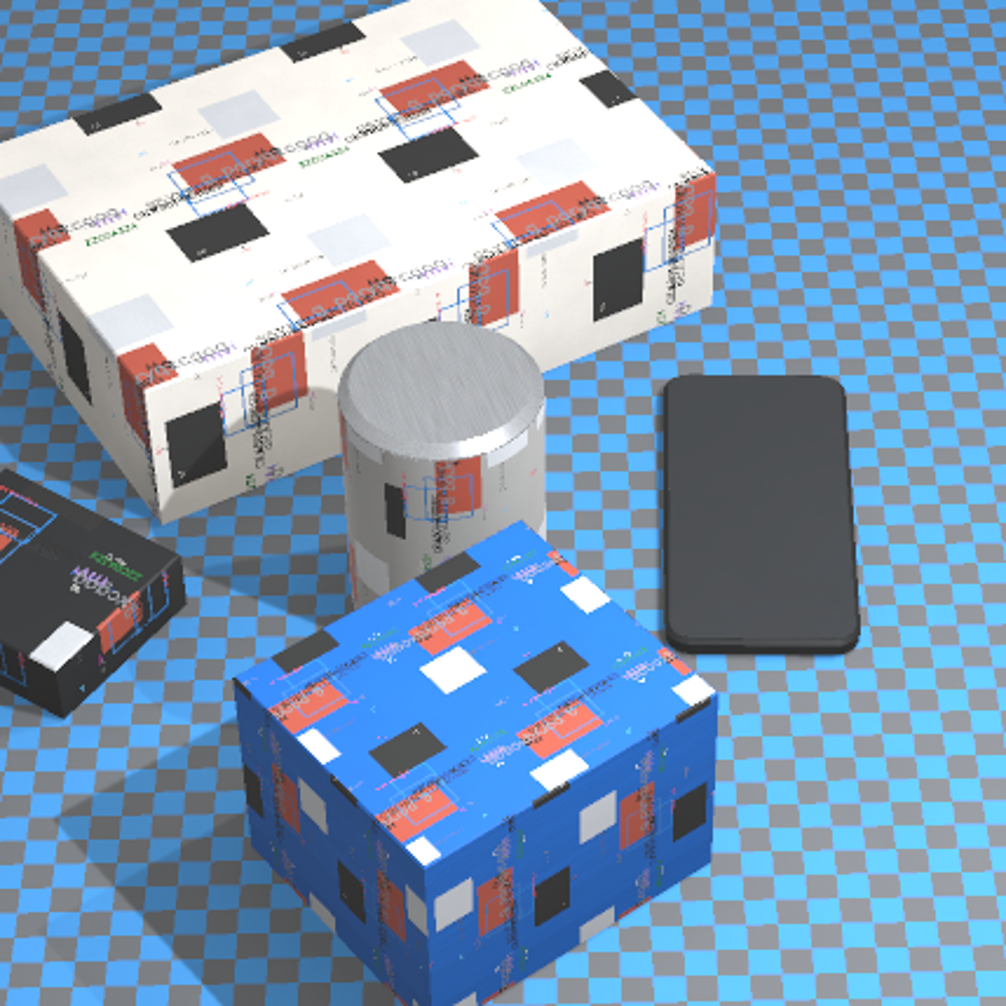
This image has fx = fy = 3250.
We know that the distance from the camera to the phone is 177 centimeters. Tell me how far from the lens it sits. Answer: 177 centimeters.
